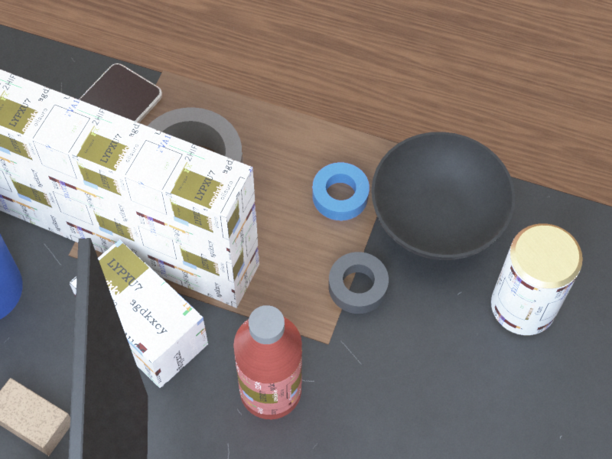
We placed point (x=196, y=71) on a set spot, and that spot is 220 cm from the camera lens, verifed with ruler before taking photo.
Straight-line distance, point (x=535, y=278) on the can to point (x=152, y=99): 48 cm.
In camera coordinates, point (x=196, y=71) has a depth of 220 cm.
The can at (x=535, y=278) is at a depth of 102 cm.
